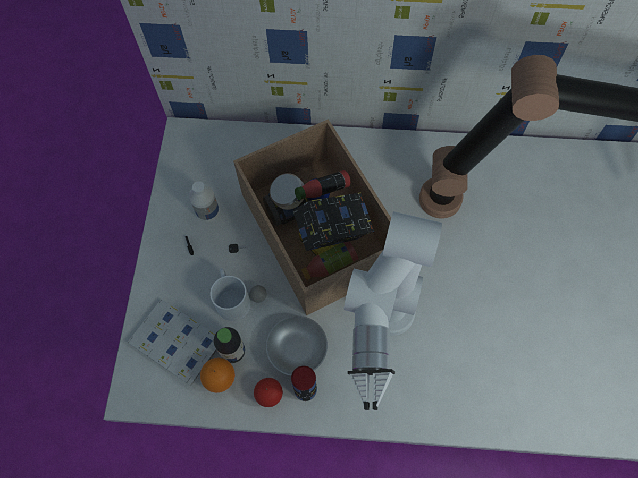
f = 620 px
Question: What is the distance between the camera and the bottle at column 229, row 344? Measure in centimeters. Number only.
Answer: 137

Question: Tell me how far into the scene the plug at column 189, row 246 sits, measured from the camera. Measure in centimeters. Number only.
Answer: 158

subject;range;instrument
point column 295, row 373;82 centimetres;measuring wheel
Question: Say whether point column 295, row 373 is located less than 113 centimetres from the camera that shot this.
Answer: yep

